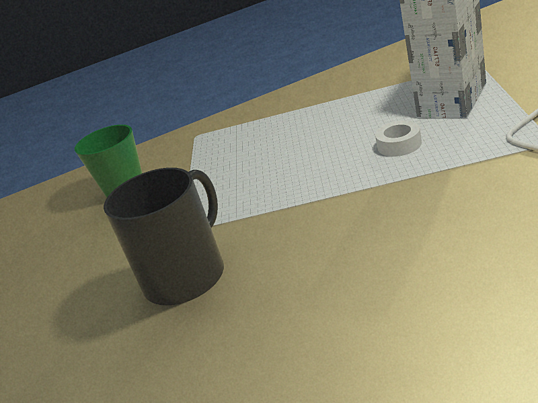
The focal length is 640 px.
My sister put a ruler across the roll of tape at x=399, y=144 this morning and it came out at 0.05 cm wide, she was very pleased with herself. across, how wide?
I think there's been a mix-up: it looks like 0.05 m, not 0.05 cm.

